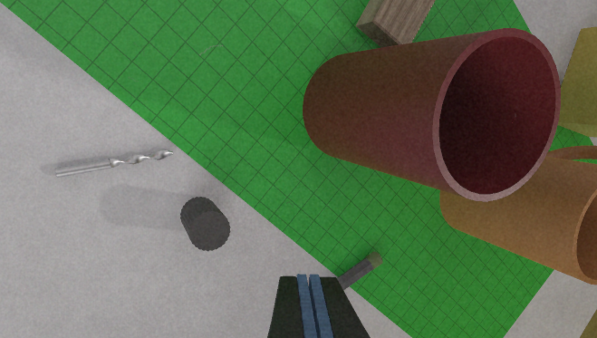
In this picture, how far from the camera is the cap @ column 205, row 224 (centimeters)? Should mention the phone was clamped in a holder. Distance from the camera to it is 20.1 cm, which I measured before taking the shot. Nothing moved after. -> 20.1
